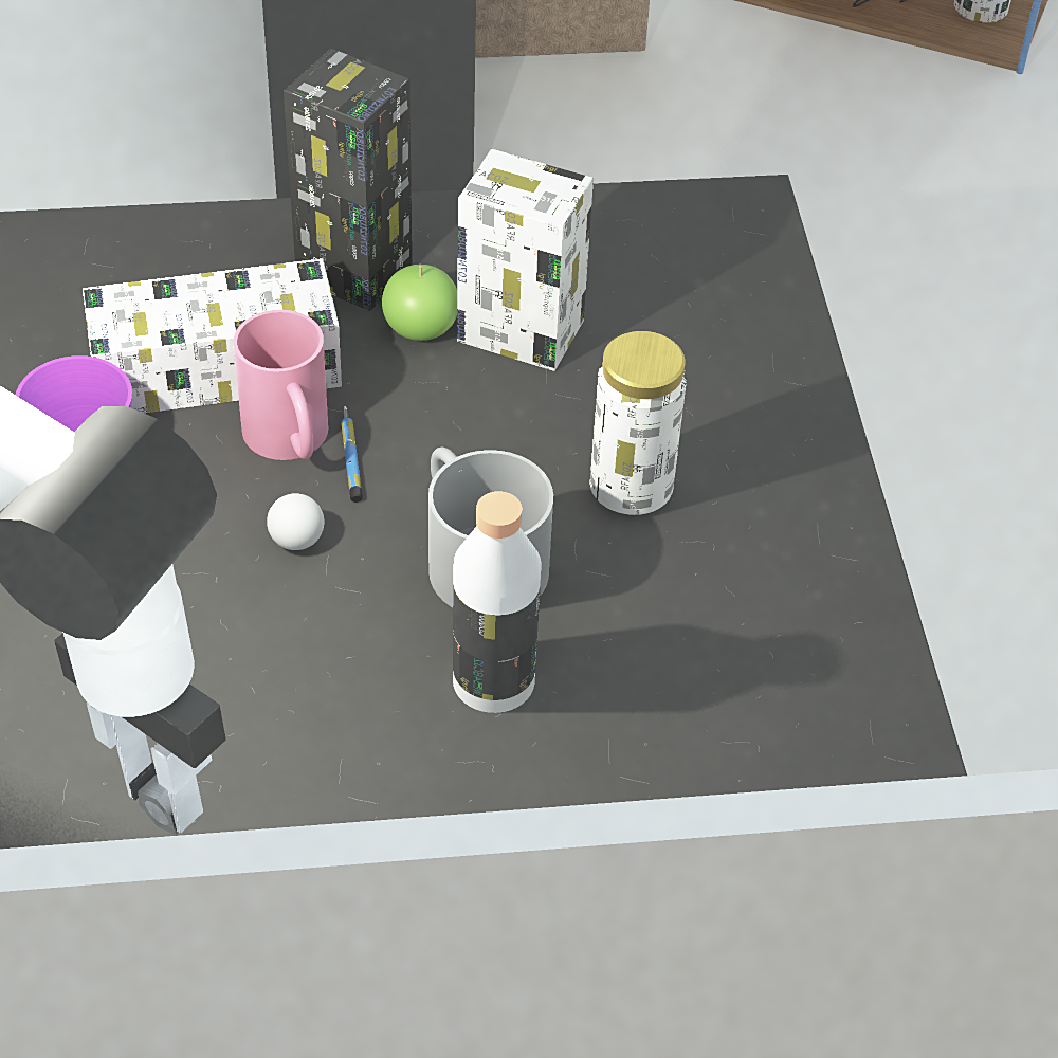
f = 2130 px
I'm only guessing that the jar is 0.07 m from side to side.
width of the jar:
0.06 m.
